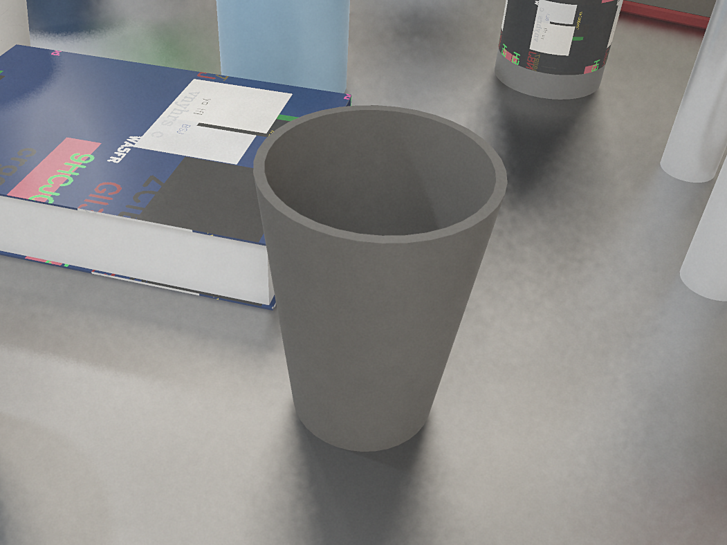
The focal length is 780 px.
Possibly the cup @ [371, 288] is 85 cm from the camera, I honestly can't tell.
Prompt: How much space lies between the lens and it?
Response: 19.9 cm

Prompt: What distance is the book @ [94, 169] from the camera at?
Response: 31.5 cm

